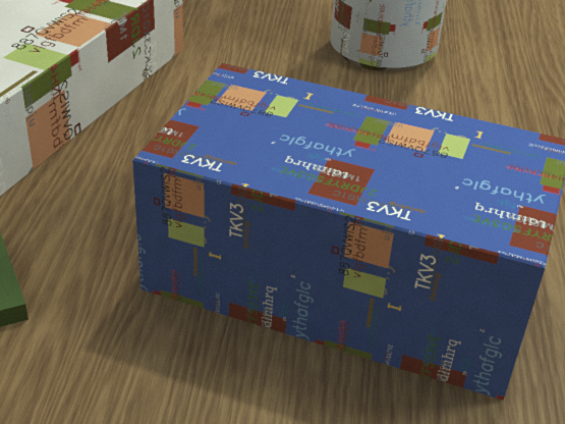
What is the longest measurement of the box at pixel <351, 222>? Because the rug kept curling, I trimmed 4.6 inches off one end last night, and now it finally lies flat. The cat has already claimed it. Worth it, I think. 6.2 inches end to end.
